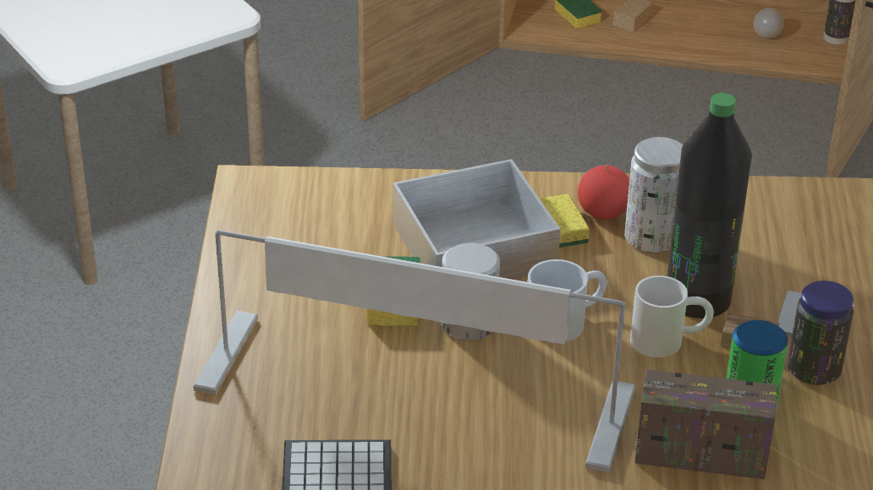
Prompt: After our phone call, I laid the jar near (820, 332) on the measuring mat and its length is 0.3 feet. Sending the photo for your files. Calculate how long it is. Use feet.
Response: 0.3 feet

